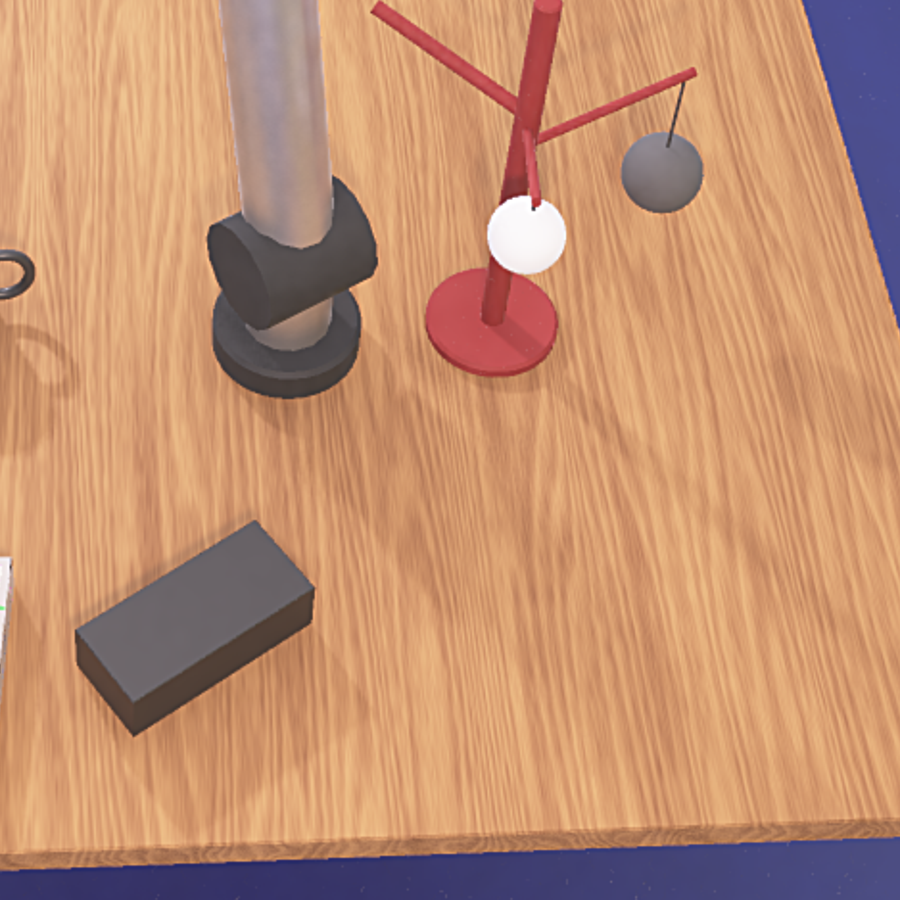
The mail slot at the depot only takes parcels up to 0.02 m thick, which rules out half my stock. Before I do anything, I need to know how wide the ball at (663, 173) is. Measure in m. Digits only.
0.07
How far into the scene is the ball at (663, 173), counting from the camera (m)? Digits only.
1.88
